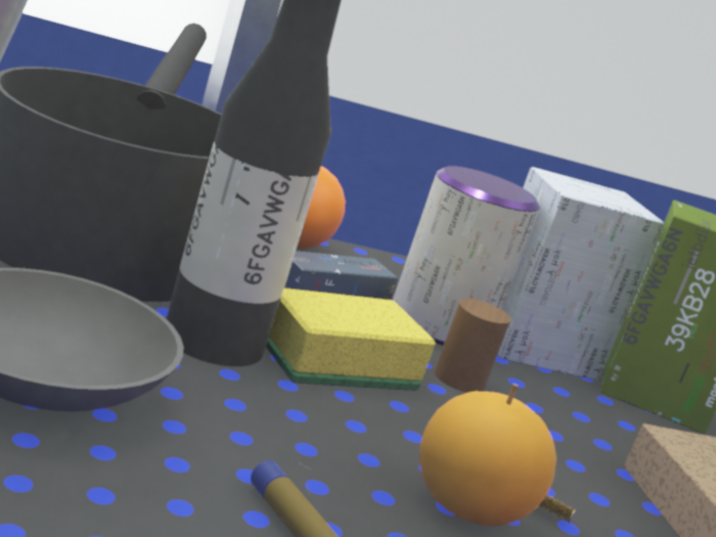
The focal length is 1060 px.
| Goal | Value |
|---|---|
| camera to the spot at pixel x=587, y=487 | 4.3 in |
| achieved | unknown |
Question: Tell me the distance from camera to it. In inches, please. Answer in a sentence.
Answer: The camera sees the spot at pixel x=587, y=487 at a depth of 23.2 in.

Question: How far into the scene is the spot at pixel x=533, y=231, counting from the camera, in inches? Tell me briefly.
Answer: The depth of the spot at pixel x=533, y=231 is 28.6 in.

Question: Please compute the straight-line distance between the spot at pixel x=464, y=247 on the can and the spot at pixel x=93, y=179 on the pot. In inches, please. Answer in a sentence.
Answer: Between the spot at pixel x=464, y=247 on the can and the spot at pixel x=93, y=179 on the pot, the distance is 9.6 in.

